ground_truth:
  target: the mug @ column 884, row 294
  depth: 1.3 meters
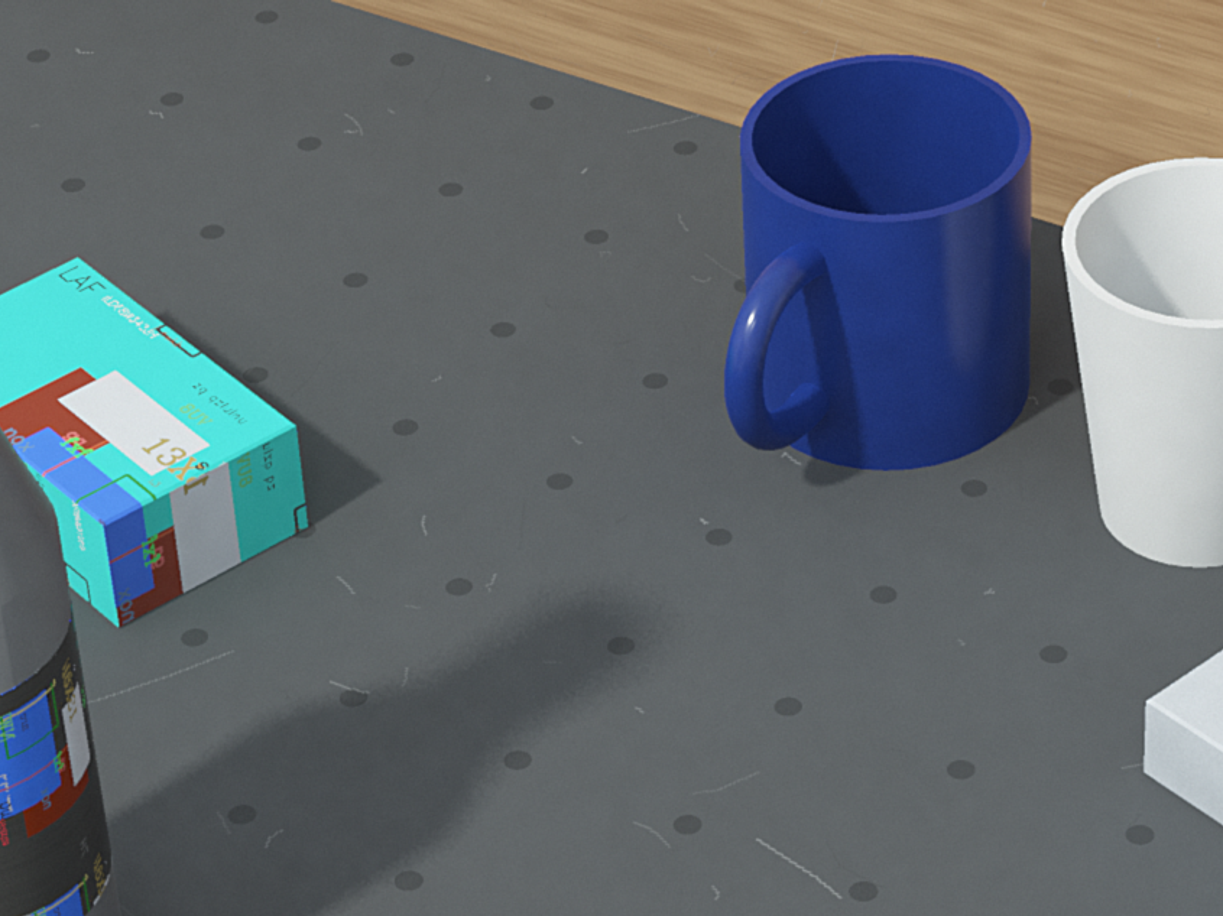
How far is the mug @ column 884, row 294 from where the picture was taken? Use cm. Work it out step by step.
Depth = 130.0 cm (from the question)
So the depth is 130.0 cm.
